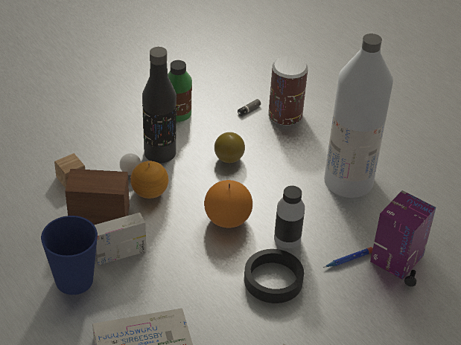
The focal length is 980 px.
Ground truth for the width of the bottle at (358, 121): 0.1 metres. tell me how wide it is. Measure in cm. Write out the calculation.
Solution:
Physical size ≈ 10.0 cm (your figure)
There's nothing to calculate: the width is 10.0 cm.
